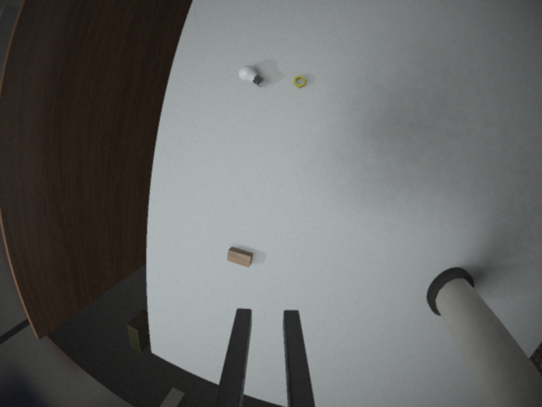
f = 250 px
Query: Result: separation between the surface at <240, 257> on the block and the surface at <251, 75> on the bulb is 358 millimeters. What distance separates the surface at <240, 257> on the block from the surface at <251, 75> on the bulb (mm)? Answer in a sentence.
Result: It comes to 358 millimeters.
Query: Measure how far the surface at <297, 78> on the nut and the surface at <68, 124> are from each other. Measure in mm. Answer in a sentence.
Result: It comes to 691 millimeters.
